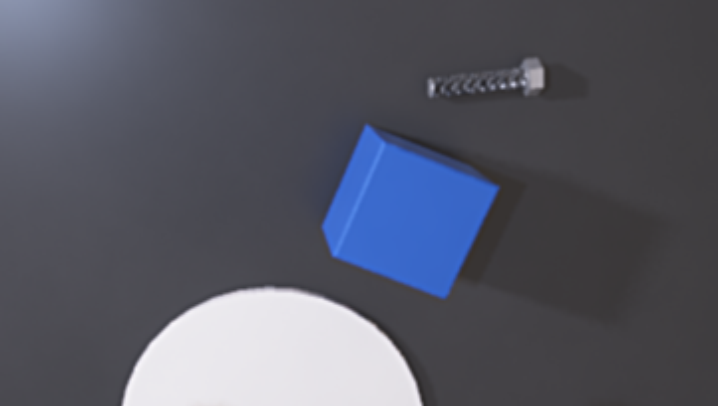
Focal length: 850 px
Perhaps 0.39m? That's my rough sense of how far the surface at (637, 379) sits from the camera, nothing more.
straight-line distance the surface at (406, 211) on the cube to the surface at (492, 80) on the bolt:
0.052m
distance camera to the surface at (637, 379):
0.295m
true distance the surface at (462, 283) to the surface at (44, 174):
0.137m
